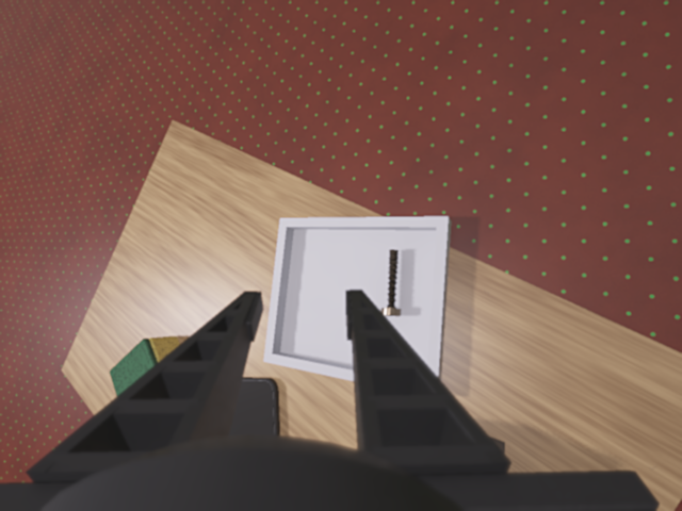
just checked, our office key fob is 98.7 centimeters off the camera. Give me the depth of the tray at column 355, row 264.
Looks like 28.8 centimeters.
